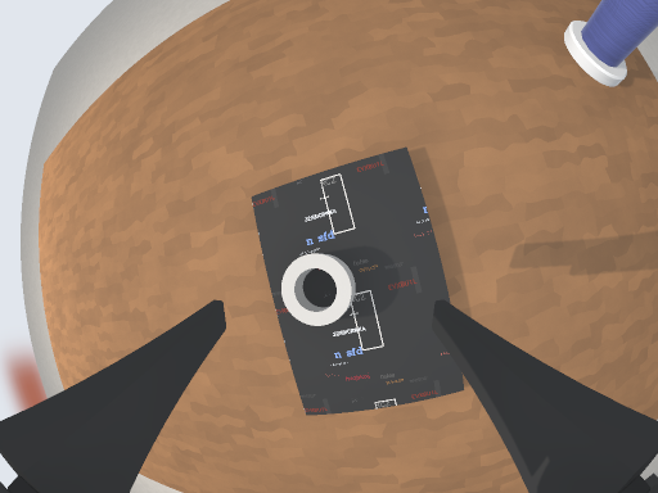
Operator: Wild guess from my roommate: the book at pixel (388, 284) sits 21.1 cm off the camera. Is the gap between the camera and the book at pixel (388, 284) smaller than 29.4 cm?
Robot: Yep
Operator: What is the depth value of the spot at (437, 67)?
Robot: Approx. 20.5 cm
